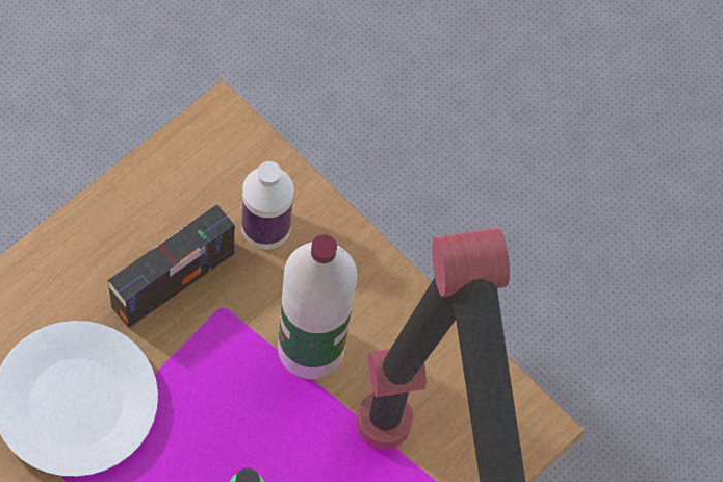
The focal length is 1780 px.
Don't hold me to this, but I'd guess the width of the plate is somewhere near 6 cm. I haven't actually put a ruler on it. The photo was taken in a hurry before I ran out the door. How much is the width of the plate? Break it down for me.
Distance: about 231.4 cm
Opposite edges: (1, 435), (148, 361)
Span in pixels = sqrt((148 - 1)^2 + (435 - 361)^2) = 165 px
Actual span = distance * span in pixels / focal length = 231.4 * 165 / 1780 = 21.4 cm
